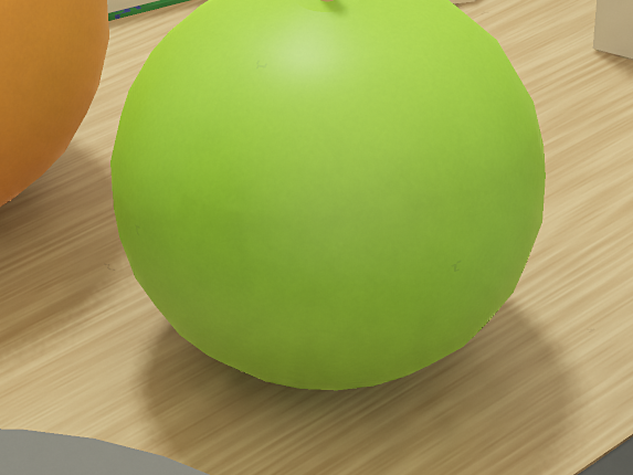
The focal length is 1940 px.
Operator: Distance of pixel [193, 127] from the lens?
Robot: 258 mm.
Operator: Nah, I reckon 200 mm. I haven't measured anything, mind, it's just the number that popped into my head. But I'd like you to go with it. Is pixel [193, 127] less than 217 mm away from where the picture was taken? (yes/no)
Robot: No.
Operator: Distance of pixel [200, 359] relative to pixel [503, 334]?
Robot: 47 mm.
